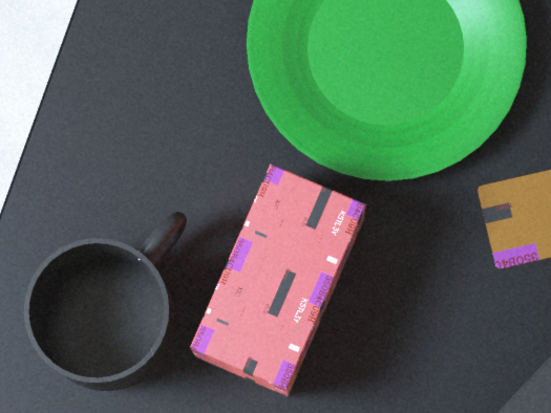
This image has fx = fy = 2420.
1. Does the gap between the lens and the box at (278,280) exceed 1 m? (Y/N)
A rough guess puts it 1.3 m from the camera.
Y
